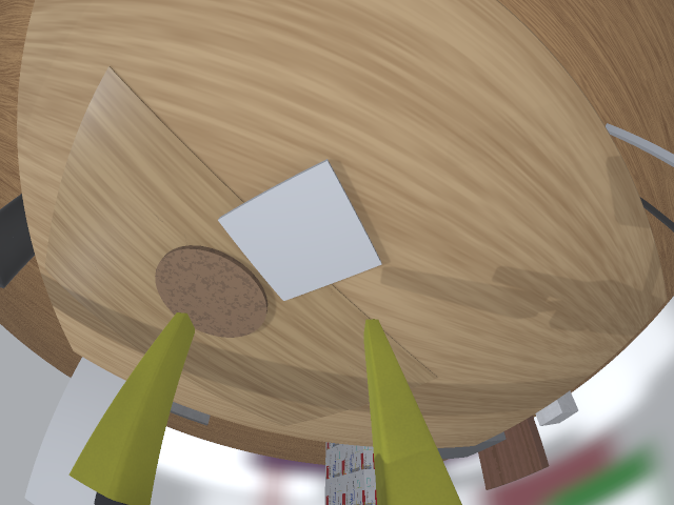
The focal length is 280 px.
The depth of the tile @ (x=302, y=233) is 0.148 m.
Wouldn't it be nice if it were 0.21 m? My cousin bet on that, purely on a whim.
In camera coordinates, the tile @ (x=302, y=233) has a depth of 0.148 m.
